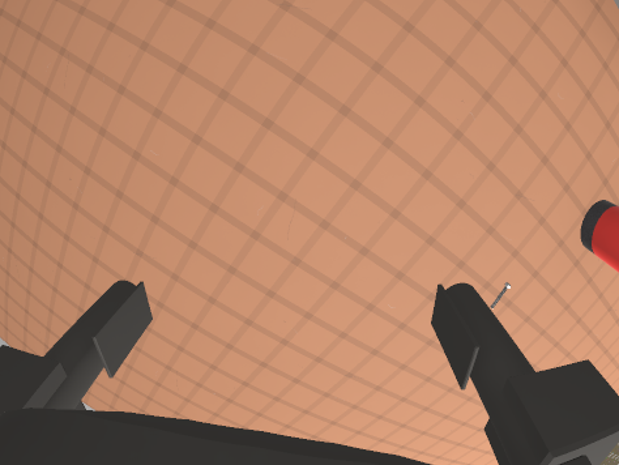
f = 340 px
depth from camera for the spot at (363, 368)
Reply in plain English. Roughly 25.3 cm from the viewpoint.
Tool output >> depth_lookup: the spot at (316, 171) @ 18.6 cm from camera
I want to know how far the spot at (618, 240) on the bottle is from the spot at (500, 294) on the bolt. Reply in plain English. I get 9.4 cm.
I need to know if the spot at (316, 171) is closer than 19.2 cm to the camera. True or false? true
